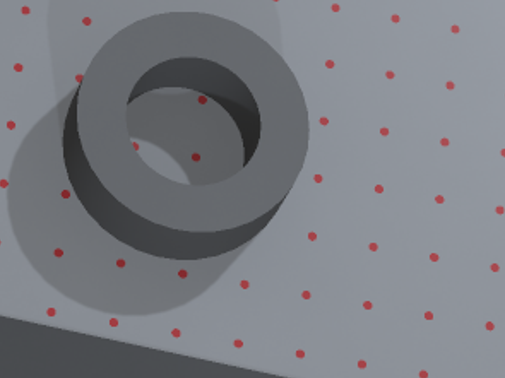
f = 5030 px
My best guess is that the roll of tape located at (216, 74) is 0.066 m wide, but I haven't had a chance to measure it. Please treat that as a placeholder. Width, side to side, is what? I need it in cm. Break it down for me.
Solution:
Distance from the camera ≈ 116.3 cm
Opposite edges: (81, 84), (290, 188)
Span in pixels = √((290 - 81)² + (188 - 84)²) = 233 px
Actual span = distance from the camera · span in pixels / focal length = 116.3 · 233 / 5030 = 5.4 cm
